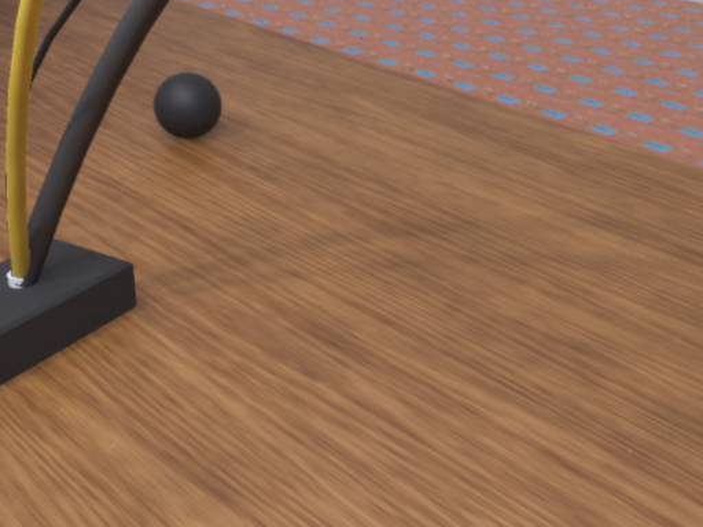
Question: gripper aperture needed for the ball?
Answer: about 4.9 centimeters

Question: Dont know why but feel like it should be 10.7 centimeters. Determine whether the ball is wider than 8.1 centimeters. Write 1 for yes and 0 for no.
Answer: 0

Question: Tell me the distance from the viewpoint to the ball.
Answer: about 76.3 centimeters

